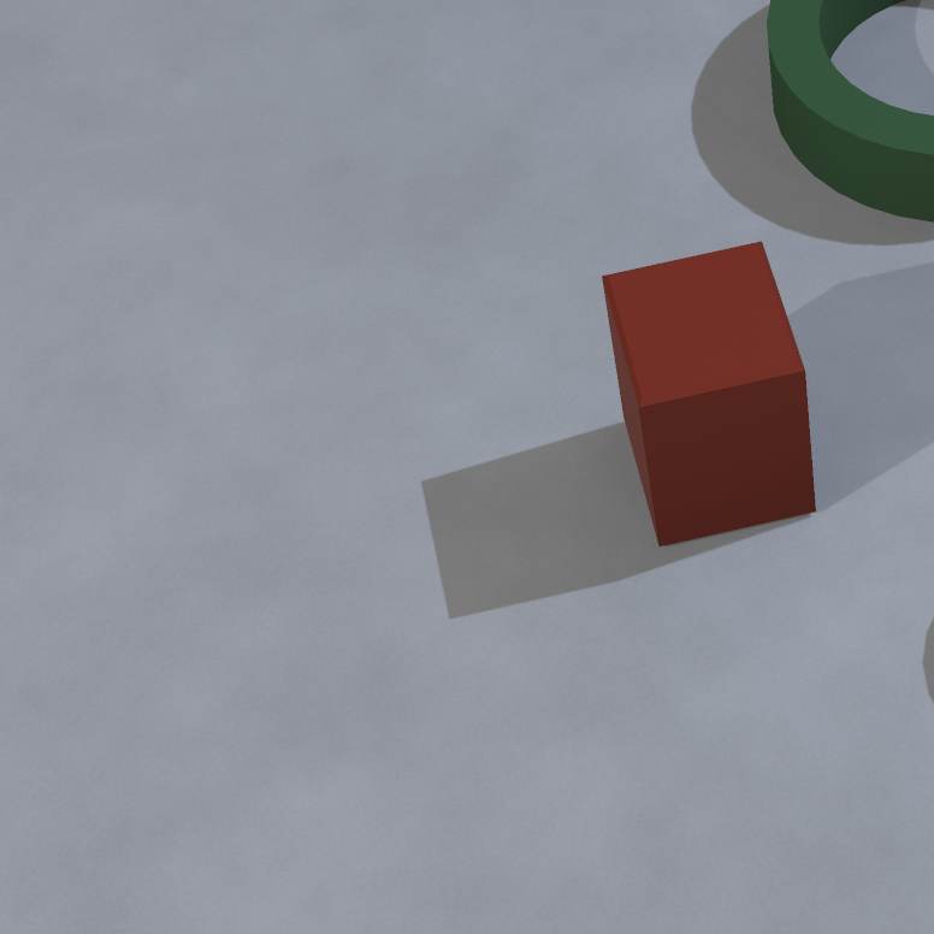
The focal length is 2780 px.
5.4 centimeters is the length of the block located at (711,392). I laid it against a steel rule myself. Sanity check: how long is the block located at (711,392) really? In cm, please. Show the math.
True span: about 5.4 cm (your figure)
No estimate is needed, so the answer is 5.4 cm.
